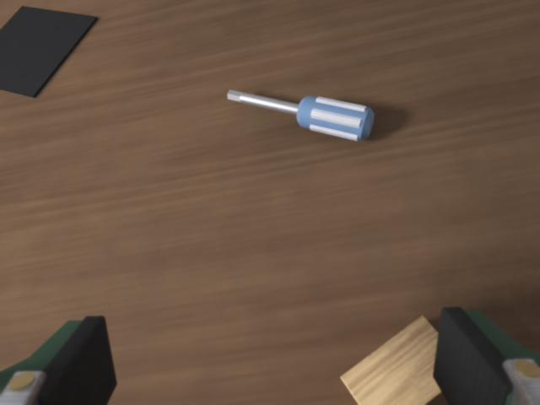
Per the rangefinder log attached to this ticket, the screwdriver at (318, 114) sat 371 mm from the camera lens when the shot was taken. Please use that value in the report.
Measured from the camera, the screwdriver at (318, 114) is 371 mm away.
